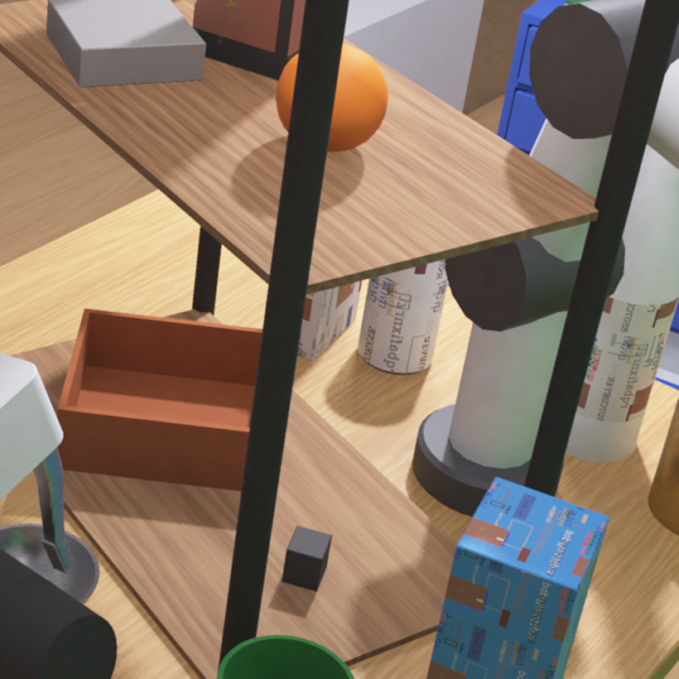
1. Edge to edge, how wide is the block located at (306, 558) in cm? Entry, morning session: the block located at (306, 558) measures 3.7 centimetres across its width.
3.7 centimetres
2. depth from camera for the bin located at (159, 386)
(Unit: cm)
166.1 centimetres
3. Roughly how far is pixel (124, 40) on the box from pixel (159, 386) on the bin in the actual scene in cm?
44.8 centimetres
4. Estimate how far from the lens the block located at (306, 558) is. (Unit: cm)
140.1 centimetres
